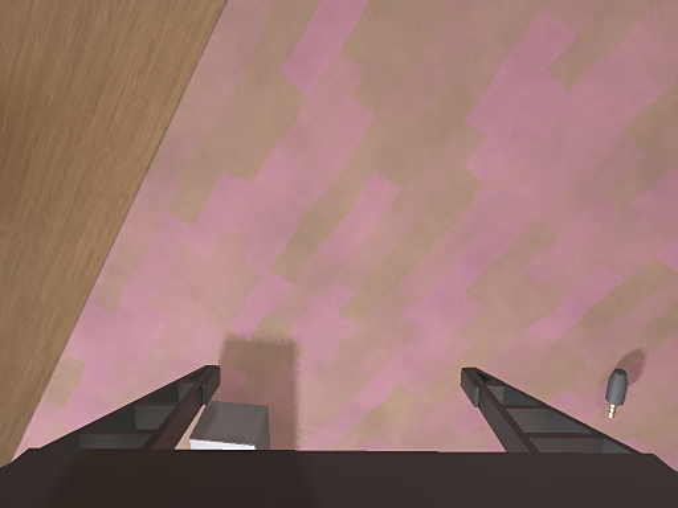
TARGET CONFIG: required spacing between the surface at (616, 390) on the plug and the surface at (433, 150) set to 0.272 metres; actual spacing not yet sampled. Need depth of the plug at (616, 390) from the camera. 0.232 metres
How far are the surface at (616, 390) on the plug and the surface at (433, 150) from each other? 0.186 metres
